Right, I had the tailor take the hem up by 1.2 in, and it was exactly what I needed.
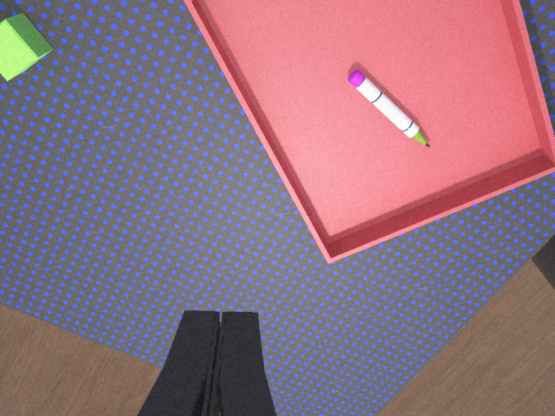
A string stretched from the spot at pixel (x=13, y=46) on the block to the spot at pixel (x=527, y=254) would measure 18.3 in.
